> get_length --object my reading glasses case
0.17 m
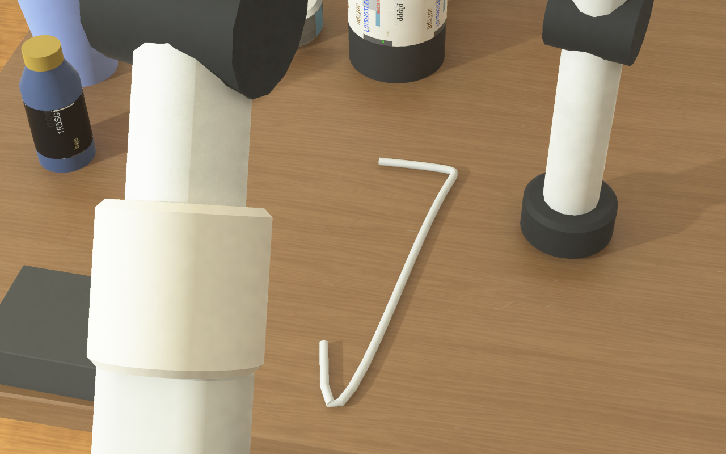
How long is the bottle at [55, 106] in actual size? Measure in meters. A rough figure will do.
0.12 m, roughly.
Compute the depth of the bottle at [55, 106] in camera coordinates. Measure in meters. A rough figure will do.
It's roughly 0.92 m from the lens.
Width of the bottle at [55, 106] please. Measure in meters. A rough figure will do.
I'd put it at 0.05 m.
